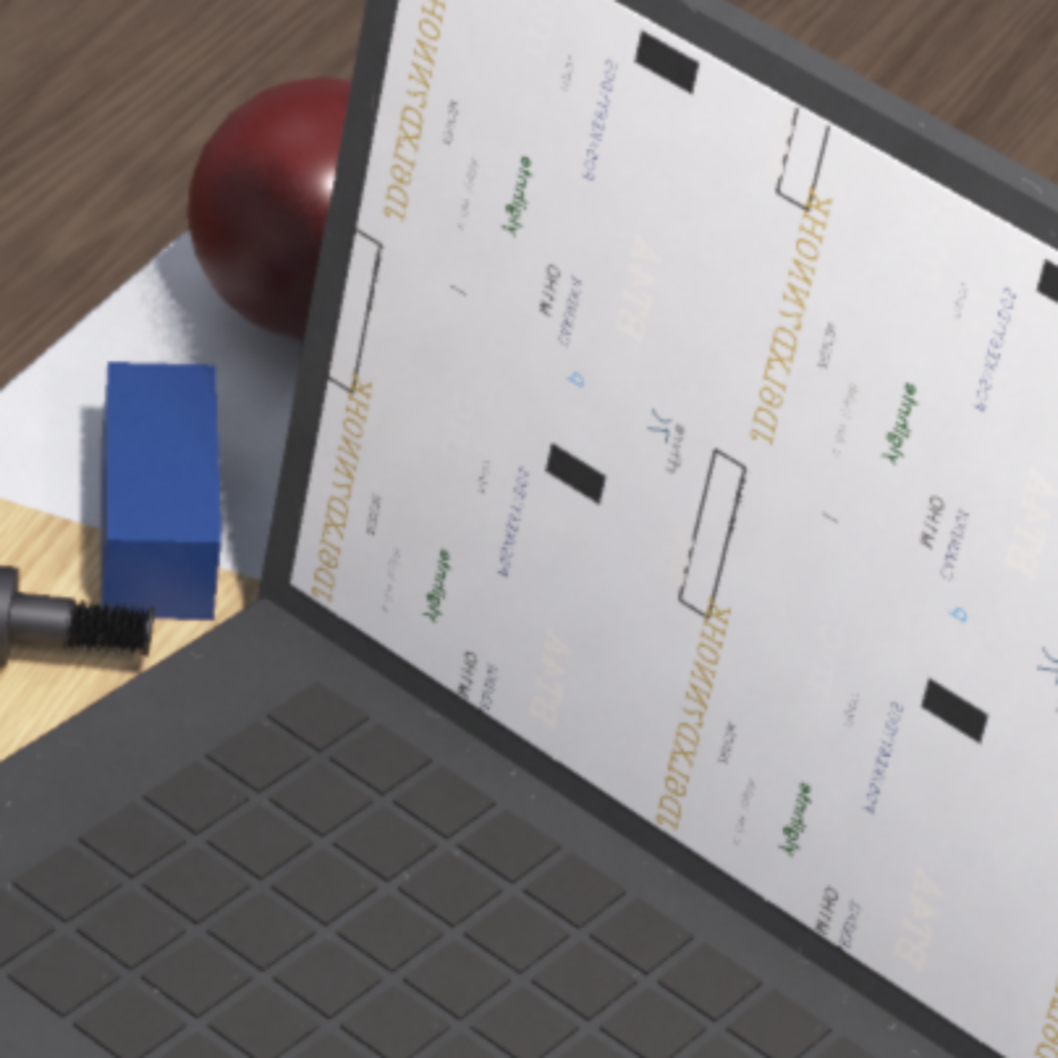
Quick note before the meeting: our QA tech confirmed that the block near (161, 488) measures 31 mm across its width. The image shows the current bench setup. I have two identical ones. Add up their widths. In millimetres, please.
It works out to 62 mm.
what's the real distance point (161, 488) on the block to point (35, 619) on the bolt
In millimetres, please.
As the crow flies, point (161, 488) on the block to point (35, 619) on the bolt is 56 mm.
